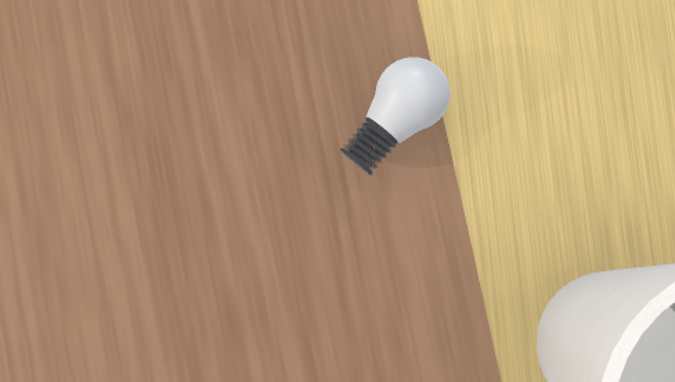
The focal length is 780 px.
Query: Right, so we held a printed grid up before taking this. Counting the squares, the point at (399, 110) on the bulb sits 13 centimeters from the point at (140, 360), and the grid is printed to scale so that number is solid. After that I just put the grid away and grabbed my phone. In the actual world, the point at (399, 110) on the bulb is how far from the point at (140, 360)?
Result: 13 centimeters
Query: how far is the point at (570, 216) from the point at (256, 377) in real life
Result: 12.4 centimeters
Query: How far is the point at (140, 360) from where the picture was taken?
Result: 28.2 centimeters
